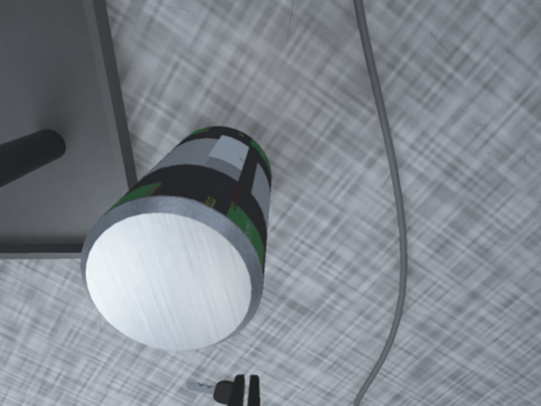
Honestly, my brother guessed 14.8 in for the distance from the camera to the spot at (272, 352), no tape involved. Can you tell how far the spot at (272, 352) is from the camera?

11.8 in

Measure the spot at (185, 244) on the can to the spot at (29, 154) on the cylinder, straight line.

5.3 in

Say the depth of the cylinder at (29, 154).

7.8 in

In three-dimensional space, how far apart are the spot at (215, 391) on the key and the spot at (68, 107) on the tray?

9.9 in

